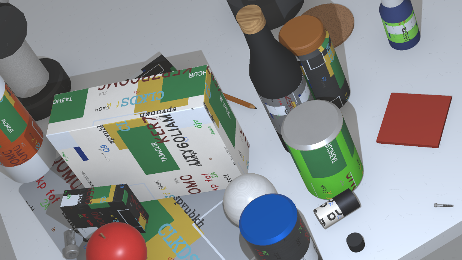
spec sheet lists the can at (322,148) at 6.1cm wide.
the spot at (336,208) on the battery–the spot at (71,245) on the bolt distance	29.6cm.
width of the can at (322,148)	6.1cm.
